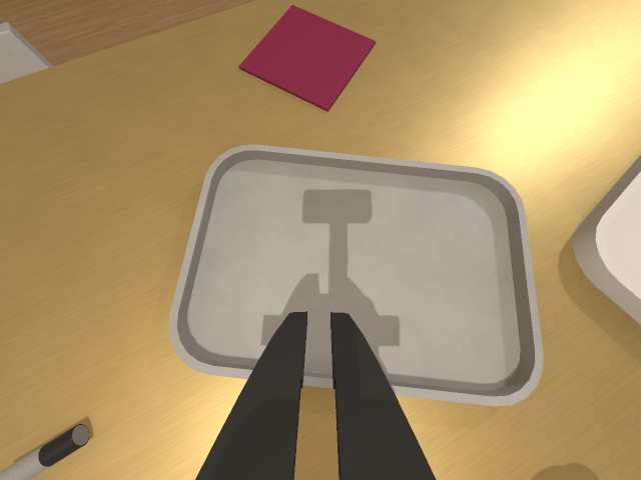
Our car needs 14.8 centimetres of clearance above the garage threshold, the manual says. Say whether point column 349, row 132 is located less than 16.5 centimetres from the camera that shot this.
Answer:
No
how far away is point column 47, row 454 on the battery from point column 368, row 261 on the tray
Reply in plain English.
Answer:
Straight-line distance, point column 368, row 261 on the tray to point column 47, row 454 on the battery: 25.2 centimetres.
